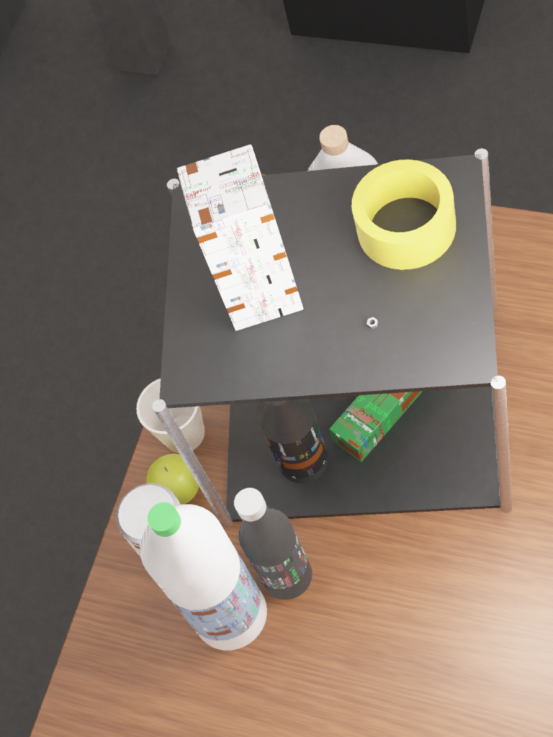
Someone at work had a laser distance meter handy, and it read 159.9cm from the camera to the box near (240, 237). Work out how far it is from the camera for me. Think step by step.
Distance ≈ 159.9 cm (given)
Answer: 159.9 cm
